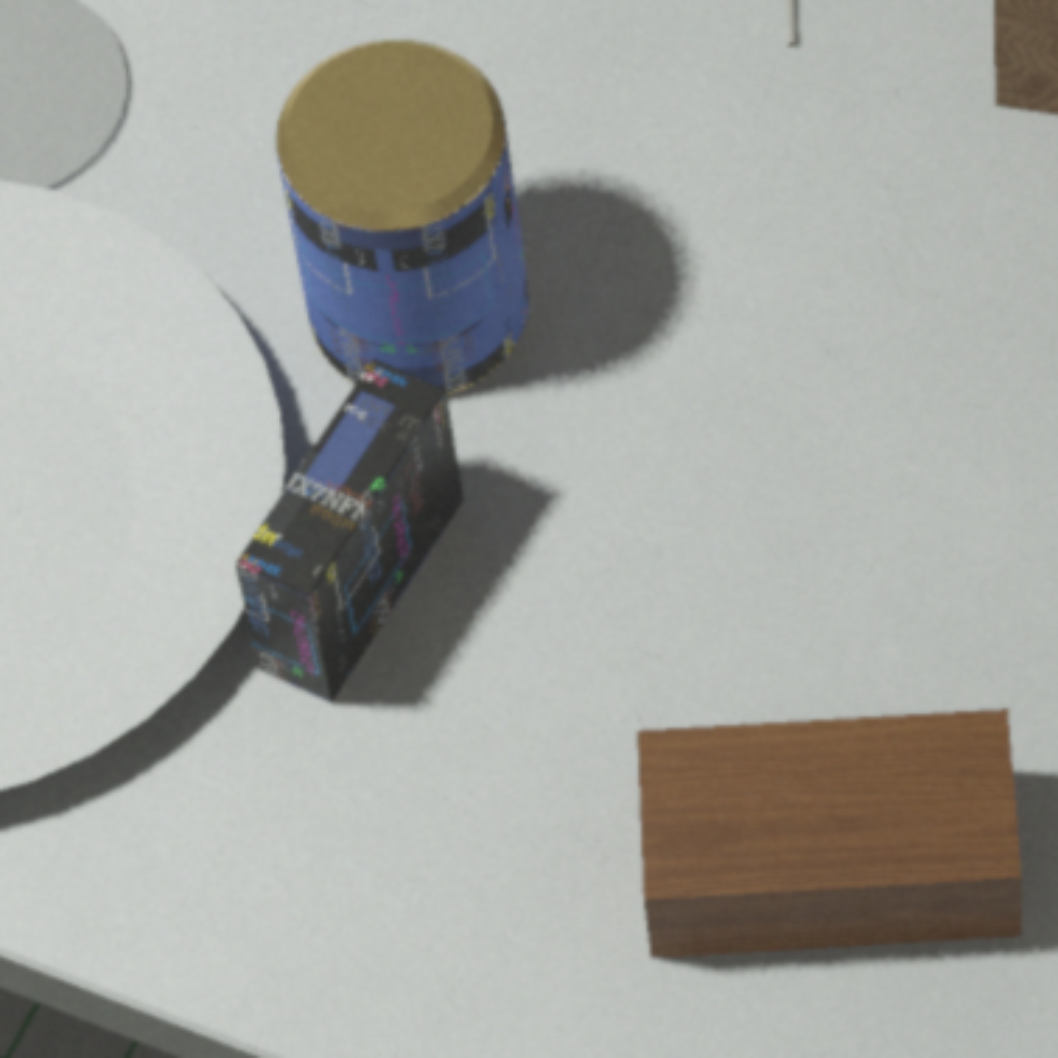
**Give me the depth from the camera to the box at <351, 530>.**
187 cm.

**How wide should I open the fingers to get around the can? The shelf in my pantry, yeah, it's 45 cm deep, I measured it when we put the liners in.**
7 cm.

